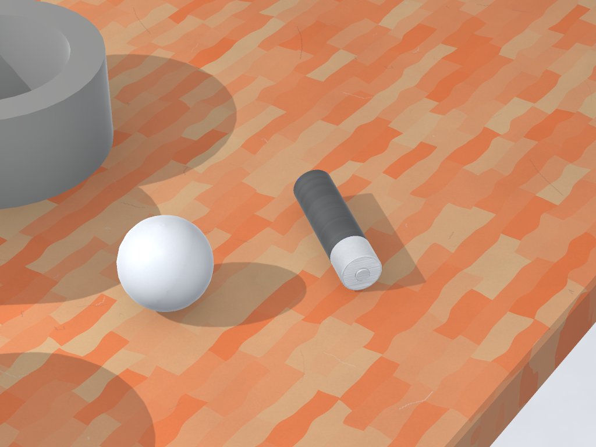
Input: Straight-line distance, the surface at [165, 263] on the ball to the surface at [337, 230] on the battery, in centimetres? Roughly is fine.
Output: 8cm
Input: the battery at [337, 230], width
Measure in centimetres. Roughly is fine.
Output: 2cm
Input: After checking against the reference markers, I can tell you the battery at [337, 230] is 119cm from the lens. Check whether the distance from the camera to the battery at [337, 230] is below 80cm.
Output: no
